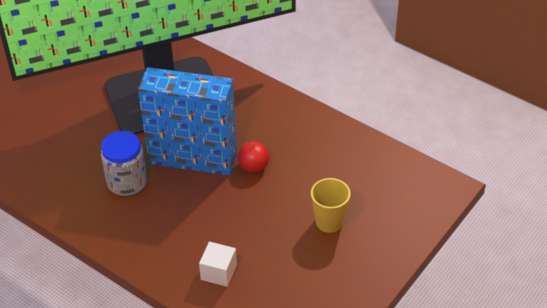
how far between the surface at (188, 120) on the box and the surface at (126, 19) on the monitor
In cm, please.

23 cm

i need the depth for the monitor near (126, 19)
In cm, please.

199 cm

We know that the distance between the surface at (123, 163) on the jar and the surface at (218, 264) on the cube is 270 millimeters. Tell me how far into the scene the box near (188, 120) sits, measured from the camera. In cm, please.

195 cm

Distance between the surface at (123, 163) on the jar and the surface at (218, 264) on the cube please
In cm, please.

27 cm

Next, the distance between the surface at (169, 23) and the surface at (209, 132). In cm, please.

25 cm

